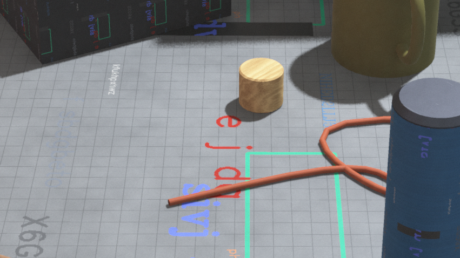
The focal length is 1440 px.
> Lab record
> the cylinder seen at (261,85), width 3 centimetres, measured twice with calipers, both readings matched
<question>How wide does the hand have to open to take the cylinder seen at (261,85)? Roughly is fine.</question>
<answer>In reality, the cylinder seen at (261,85) is 3 centimetres wide.</answer>
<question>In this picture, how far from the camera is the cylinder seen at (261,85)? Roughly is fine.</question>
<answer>Relative to the camera, the cylinder seen at (261,85) sits at a depth of 98 centimetres.</answer>
